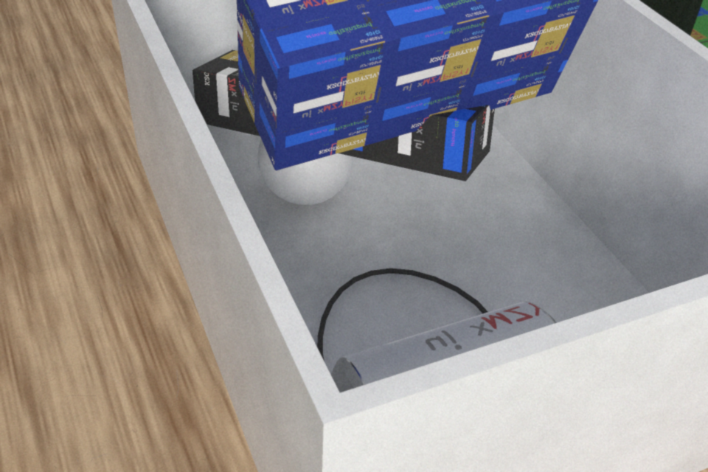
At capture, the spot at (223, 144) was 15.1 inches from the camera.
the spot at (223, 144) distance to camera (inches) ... 15.1
